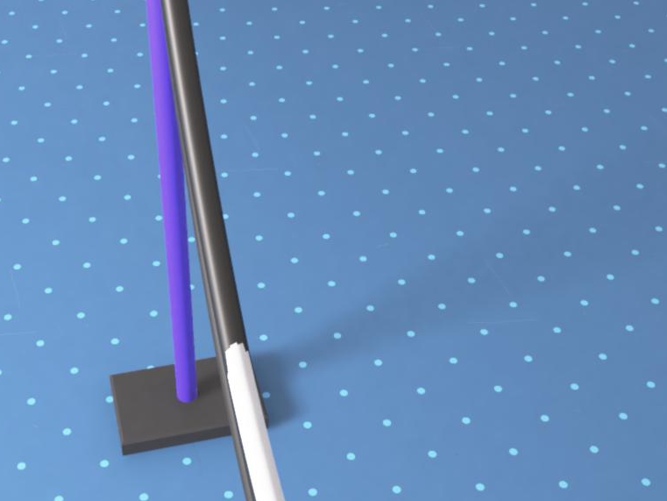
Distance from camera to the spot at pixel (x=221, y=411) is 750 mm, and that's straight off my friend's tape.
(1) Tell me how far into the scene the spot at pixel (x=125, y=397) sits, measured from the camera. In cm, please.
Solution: 75.5
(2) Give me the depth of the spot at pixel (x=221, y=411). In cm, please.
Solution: 75
